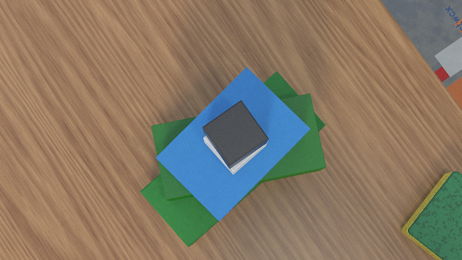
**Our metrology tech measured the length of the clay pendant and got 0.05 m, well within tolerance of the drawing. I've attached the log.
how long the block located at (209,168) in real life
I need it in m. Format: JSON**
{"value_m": 0.09}

